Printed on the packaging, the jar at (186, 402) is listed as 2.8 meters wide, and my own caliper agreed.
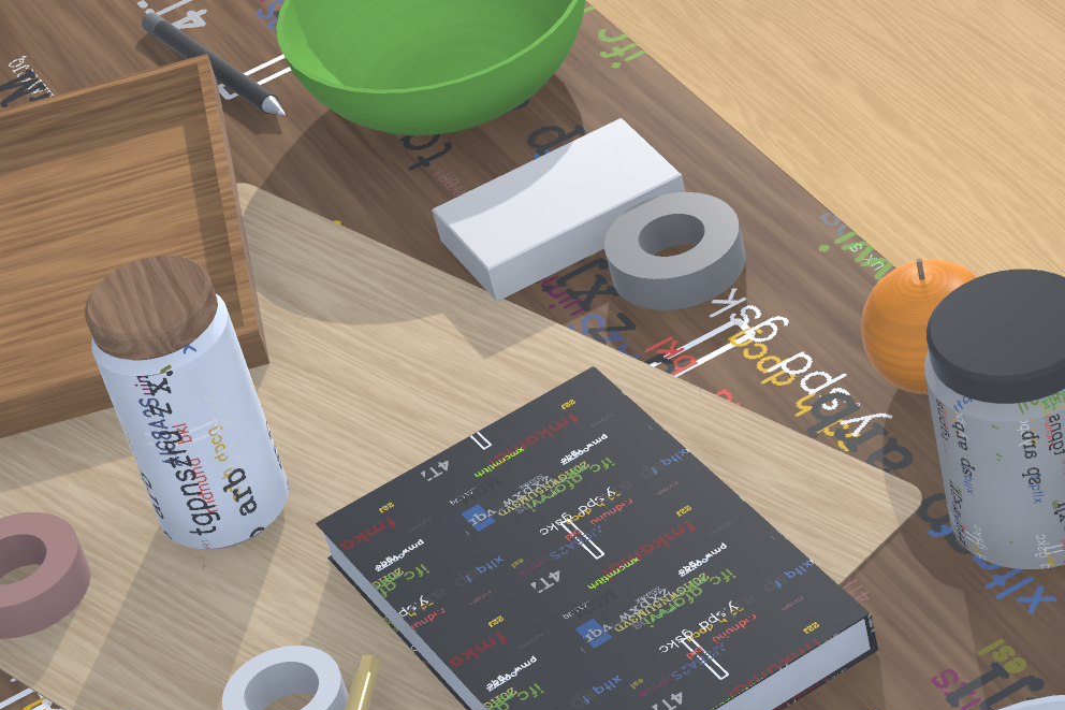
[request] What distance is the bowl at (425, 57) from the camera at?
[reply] 1.7 meters
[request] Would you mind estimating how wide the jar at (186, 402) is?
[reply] 2.8 meters can't be right. It looks like about 0.06 meters.
